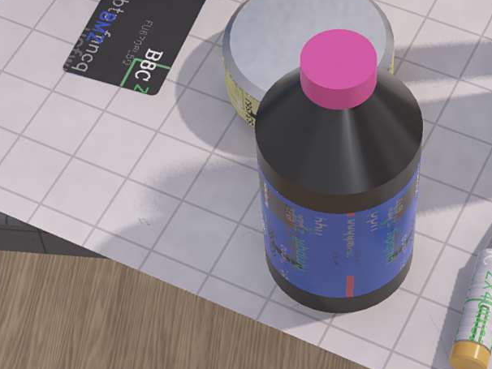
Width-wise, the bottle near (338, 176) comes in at 7 centimetres.
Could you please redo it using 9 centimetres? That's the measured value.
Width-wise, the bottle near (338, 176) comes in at 9 centimetres.
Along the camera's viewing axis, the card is 101 centimetres out.
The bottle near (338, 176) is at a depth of 76 centimetres.
